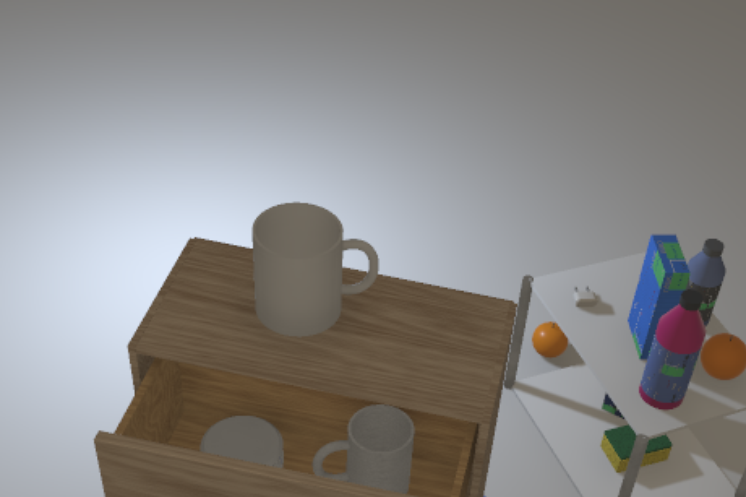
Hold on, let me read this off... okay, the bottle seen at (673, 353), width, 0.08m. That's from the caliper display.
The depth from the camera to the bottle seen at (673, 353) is 1.89m.
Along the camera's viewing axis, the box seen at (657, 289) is 1.96m out.
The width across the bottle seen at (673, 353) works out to 0.08m.
